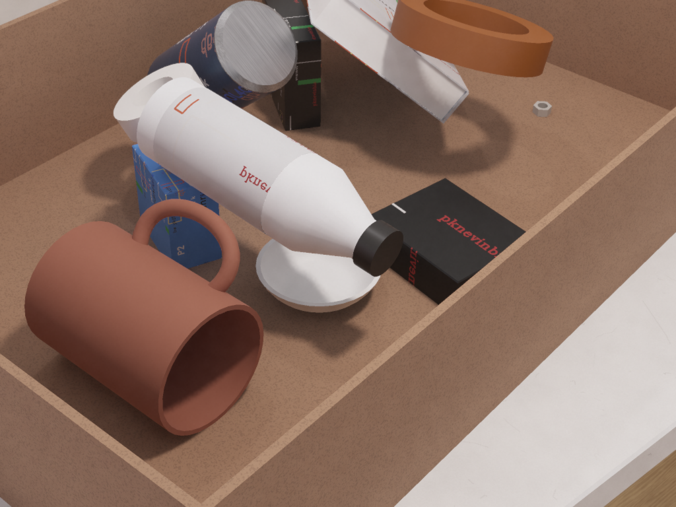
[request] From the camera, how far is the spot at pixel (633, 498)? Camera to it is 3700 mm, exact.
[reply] 3700 mm
